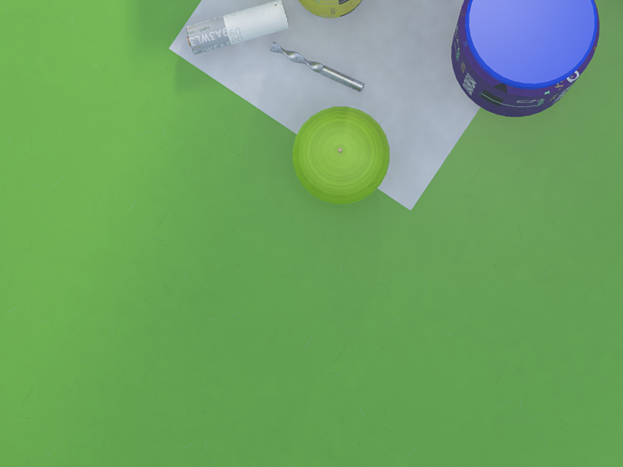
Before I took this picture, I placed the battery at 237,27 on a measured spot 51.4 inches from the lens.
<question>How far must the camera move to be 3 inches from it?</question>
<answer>48.4 inches</answer>
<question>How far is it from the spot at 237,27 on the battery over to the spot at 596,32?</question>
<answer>around 10.2 inches</answer>
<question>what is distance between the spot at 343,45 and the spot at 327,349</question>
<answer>around 8.5 inches</answer>
